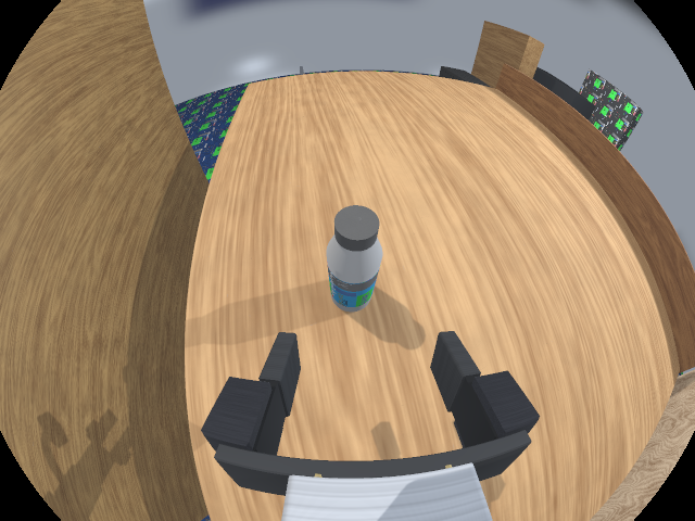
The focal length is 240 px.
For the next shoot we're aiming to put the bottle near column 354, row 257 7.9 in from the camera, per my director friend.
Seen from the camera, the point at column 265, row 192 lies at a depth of 13.3 in.
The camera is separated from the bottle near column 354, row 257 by 6.5 in.
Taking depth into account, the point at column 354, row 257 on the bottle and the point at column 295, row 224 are 6.5 in apart.
